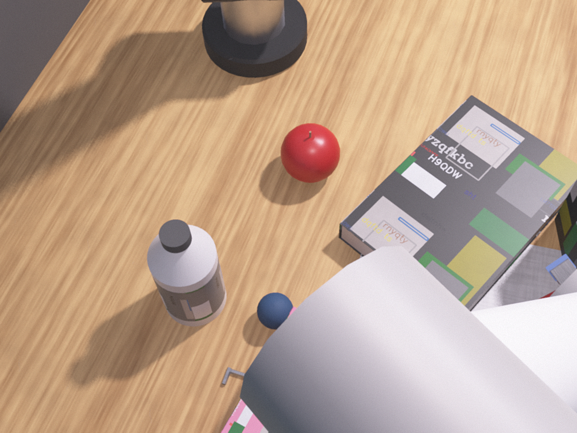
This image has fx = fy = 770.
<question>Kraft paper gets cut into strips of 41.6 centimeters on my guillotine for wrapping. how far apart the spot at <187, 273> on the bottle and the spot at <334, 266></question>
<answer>19.9 centimeters</answer>
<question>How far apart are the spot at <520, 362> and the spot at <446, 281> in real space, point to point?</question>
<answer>50 centimeters</answer>
